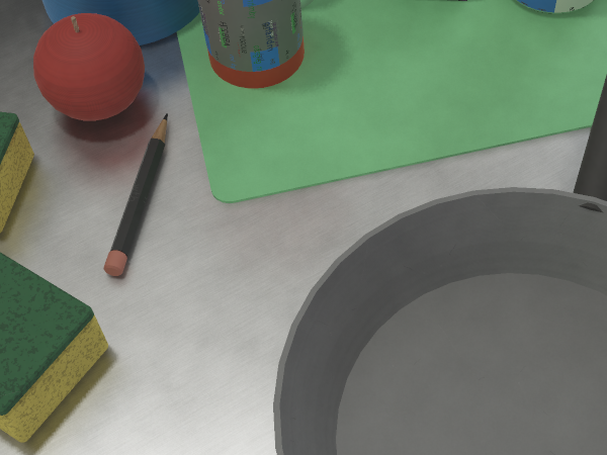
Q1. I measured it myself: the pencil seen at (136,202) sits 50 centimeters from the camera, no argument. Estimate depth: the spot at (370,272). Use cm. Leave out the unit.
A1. 44.7

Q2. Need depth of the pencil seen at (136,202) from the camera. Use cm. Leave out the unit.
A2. 50

